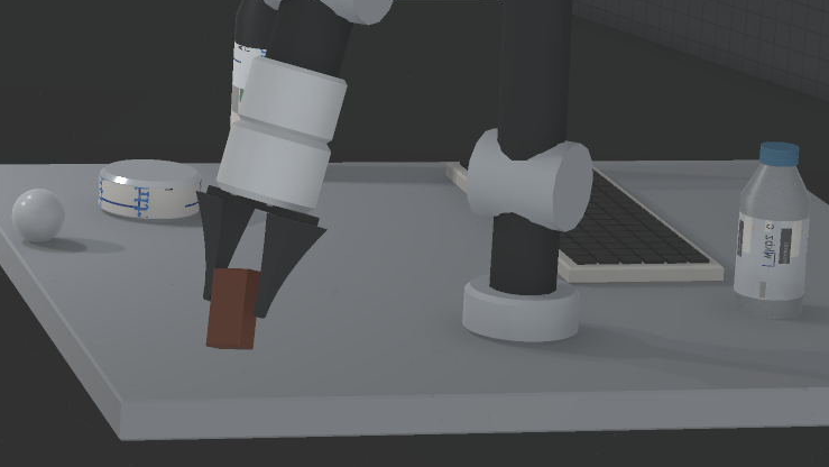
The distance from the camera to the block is 301 centimetres.
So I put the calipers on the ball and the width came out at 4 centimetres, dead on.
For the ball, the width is 4 centimetres.
